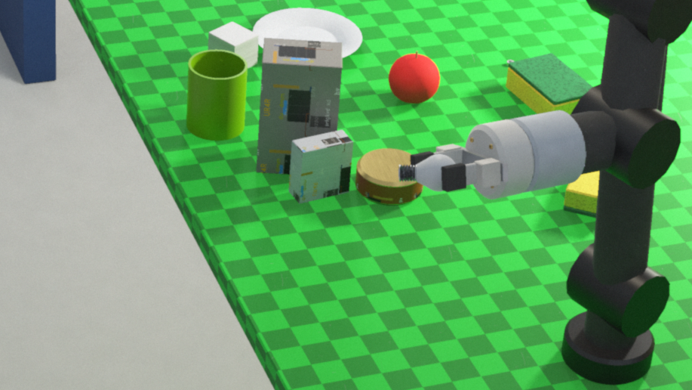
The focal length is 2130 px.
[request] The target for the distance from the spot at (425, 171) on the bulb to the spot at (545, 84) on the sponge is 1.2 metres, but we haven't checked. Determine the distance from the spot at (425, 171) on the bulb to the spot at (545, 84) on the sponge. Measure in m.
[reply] 0.86 metres
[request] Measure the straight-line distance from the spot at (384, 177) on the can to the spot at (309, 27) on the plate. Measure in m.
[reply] 0.44 metres
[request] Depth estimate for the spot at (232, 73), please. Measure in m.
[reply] 2.76 metres
